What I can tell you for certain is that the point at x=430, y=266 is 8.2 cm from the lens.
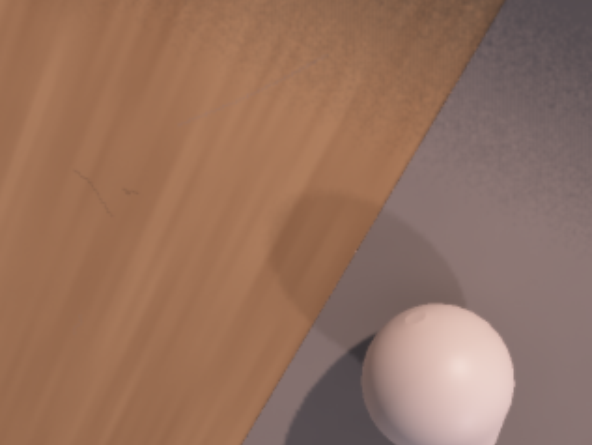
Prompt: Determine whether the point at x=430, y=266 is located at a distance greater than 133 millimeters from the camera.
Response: No.

